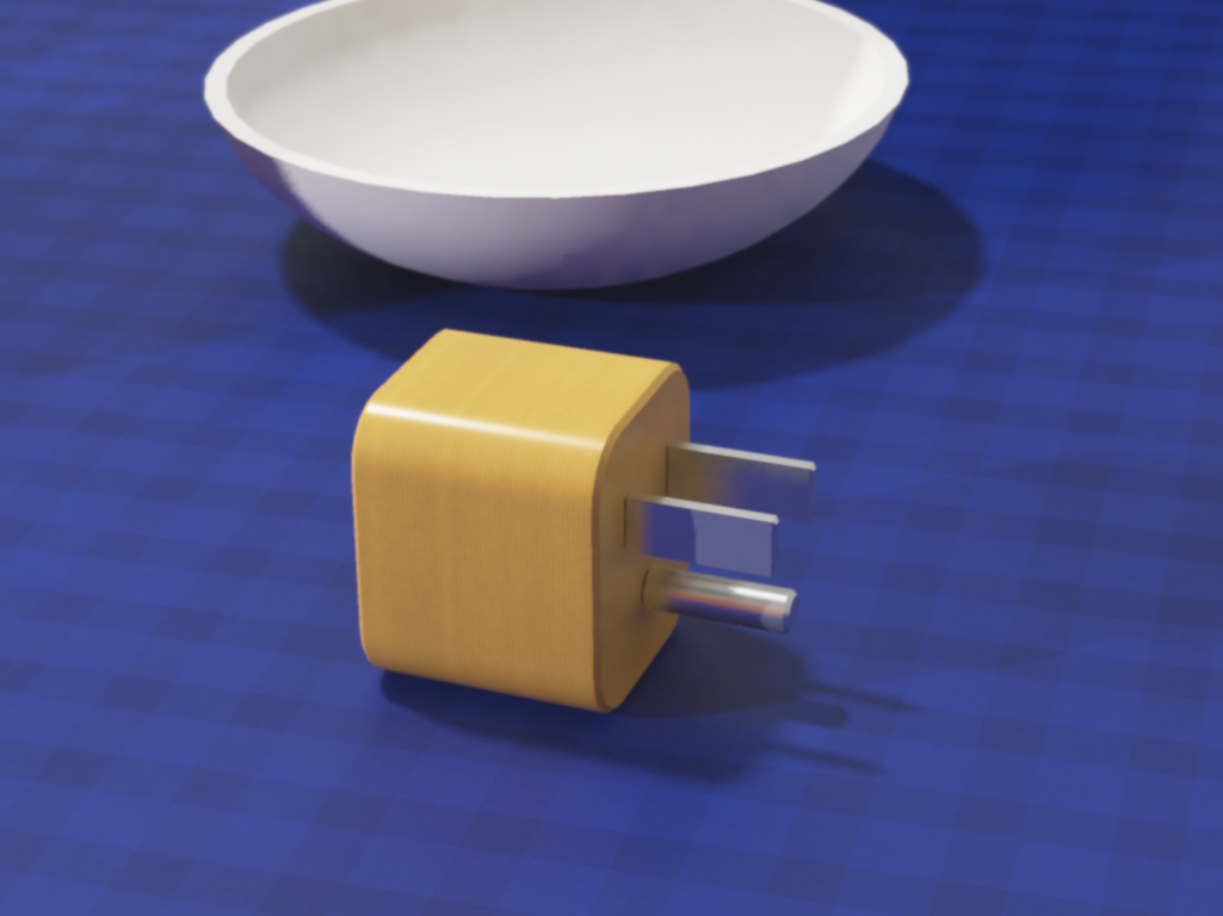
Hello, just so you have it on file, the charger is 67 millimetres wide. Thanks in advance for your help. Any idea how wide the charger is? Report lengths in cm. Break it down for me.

Real size = 6.7 cm (your figure)
No estimate is needed, so the answer is 6.7 cm.
